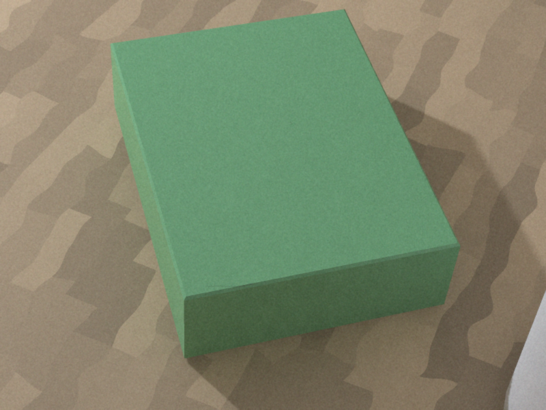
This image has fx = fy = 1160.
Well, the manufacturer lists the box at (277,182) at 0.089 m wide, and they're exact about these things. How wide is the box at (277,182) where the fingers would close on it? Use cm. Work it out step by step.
True span = 8.9 cm (given)
There's nothing to calculate: the width is 8.9 cm.
